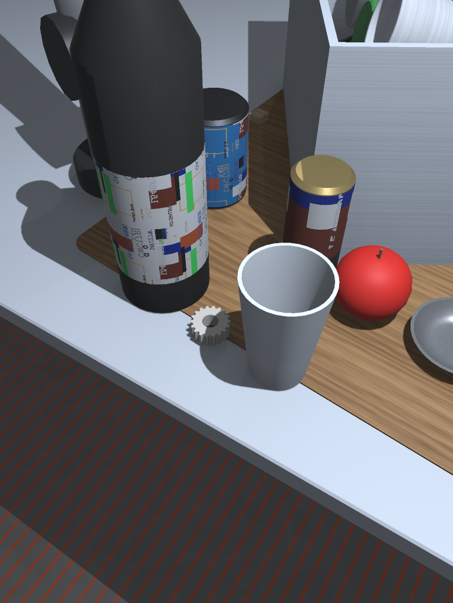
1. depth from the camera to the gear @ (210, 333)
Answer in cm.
47.2
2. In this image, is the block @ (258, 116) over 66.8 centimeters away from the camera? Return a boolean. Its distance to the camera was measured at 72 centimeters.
True
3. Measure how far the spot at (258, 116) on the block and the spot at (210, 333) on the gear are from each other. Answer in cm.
37.5
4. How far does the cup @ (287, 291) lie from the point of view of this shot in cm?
44
